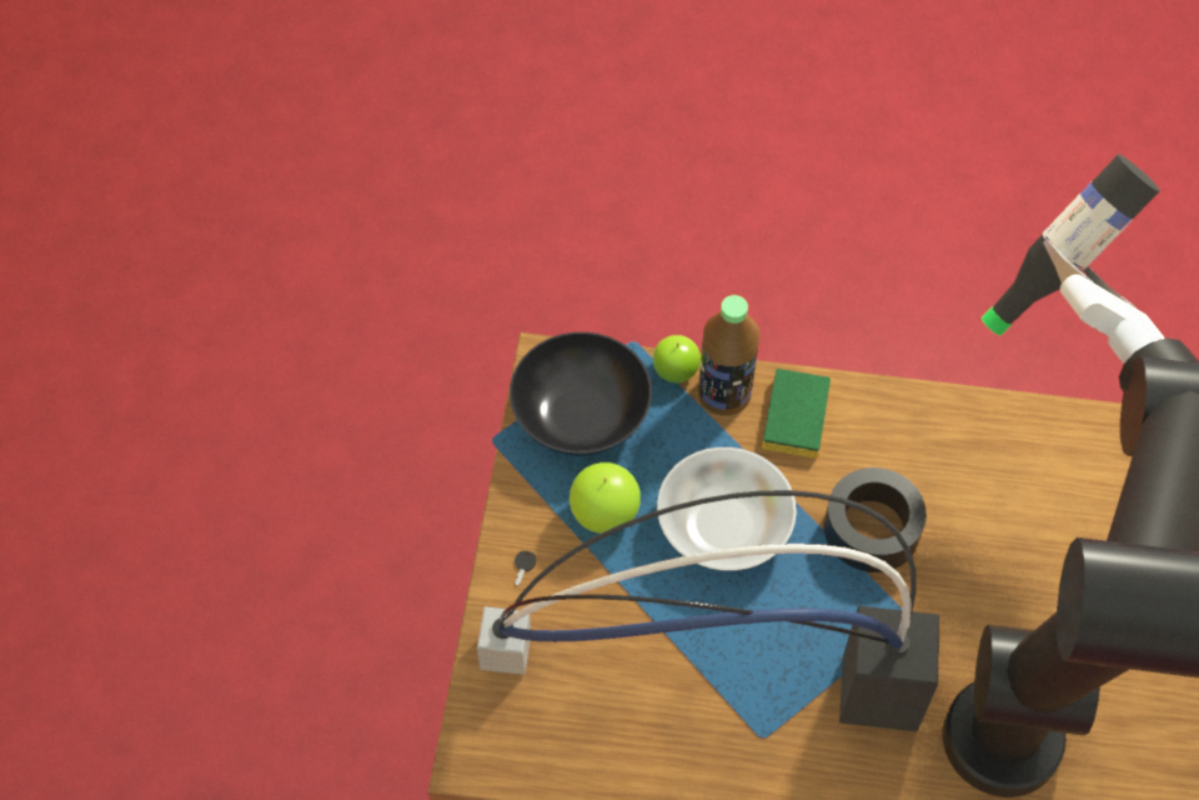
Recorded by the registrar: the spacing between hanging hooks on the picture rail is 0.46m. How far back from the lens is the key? approximately 2m
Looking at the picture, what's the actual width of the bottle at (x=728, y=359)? approximately 0.07m
